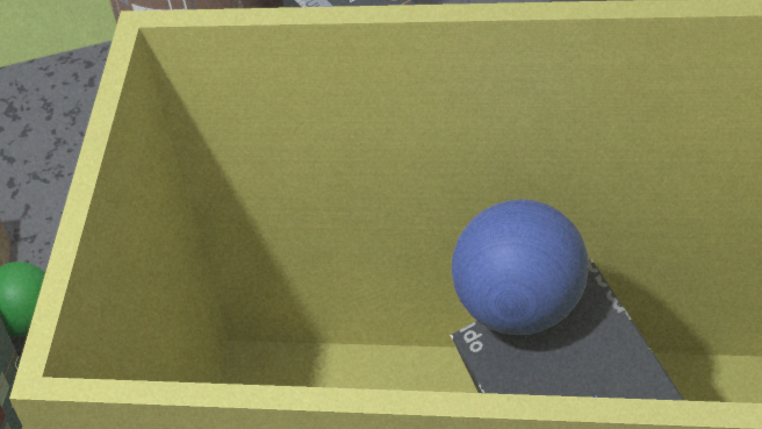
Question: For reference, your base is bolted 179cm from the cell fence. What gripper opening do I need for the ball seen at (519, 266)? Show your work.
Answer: Depth ≈ 70.1 cm
Endpoints: (472, 315), (569, 218)
Apparent span = √((569 - 472)² + (315 - 218)²) = 137 px
Focal length ≈ 1700 px
Actual span = depth × apparent span / focal length = 70.1 × 137 / 1700 = 5.6 cm
